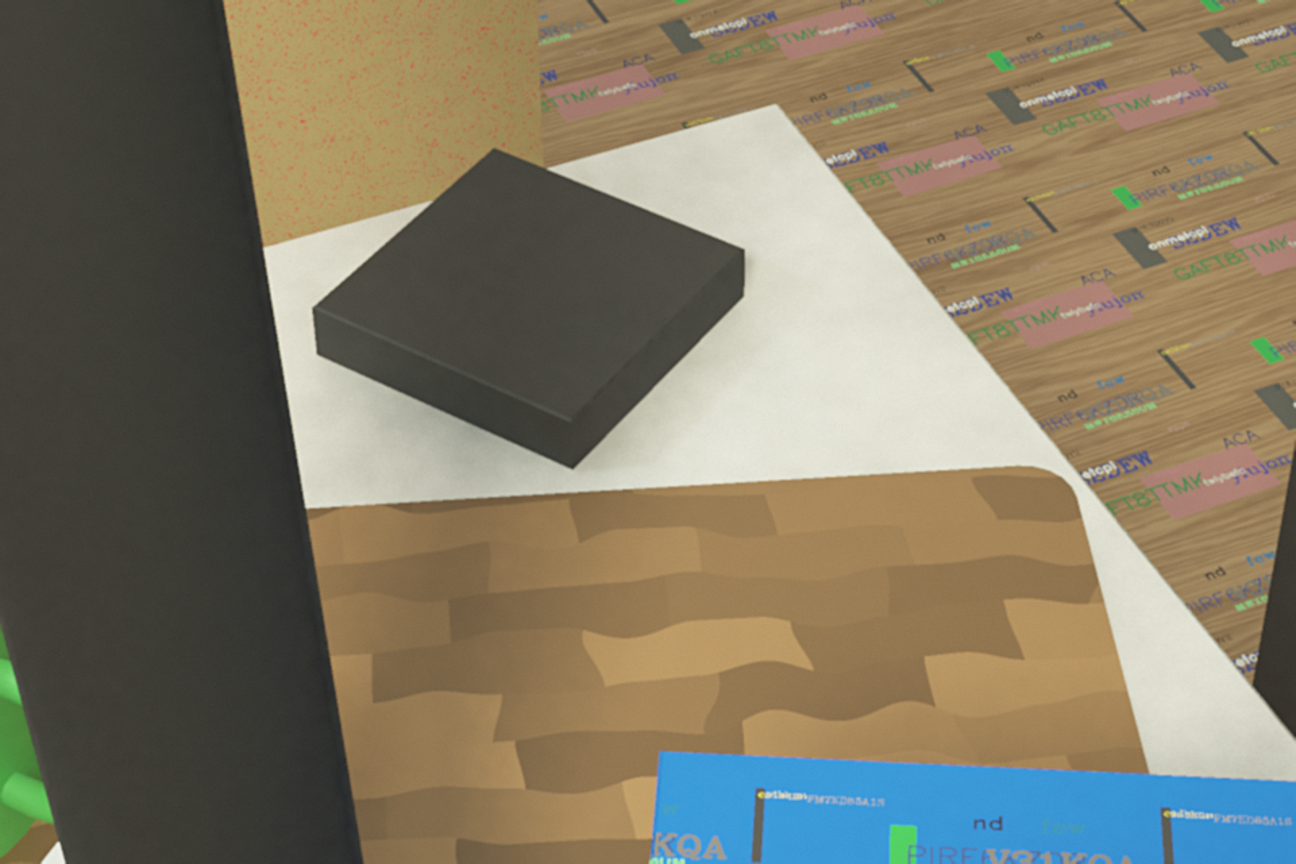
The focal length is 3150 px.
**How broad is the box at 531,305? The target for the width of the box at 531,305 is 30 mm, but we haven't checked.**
104 mm.

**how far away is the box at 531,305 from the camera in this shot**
1009 mm.

